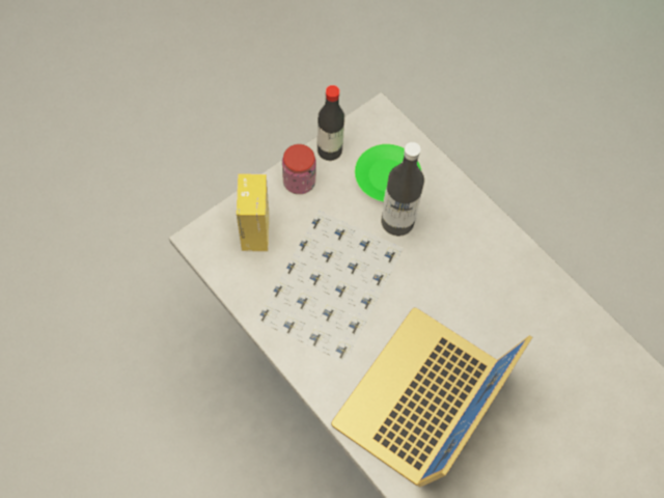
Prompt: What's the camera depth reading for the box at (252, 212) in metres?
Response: around 1.8 m

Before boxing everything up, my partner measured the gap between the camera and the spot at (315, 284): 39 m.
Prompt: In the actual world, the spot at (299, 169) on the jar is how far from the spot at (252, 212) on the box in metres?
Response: around 0.2 m

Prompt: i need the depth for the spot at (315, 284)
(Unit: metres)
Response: 39 m can't be right. It looks like about 1.9 m.

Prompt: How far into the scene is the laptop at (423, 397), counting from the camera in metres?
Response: around 1.8 m

